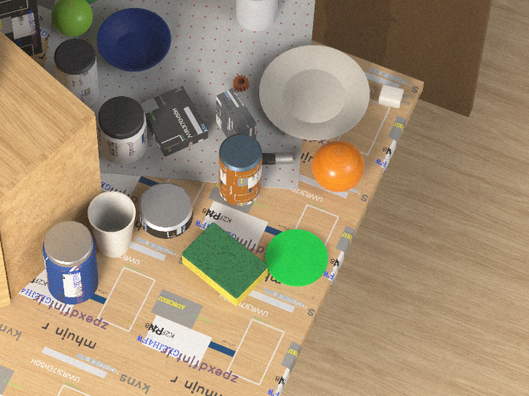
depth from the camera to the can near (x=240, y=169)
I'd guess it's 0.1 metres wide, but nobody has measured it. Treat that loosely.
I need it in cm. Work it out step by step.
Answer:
Real span: about 6.4 cm
Edges: (219, 169), (261, 170)
Span in pixels = sqrt((261 - 219)^2 + (170 - 169)^2) = 42 px
Focal length: about 2440 px
Depth = focal length * real span / span in pixels = 2440 * 6.4 / 42 = 371.8 cm
